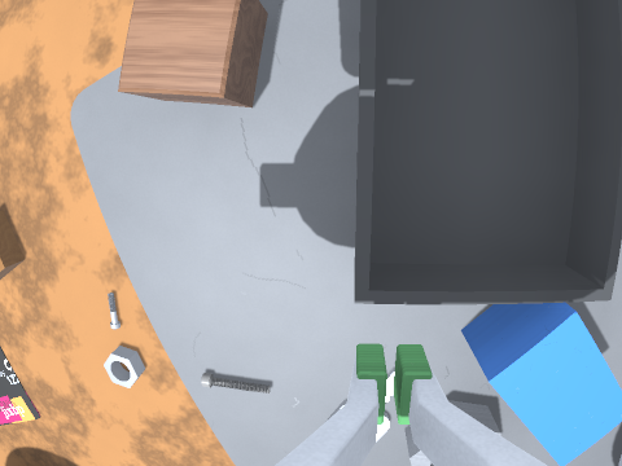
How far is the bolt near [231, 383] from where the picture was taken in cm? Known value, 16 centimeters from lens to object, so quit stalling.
16
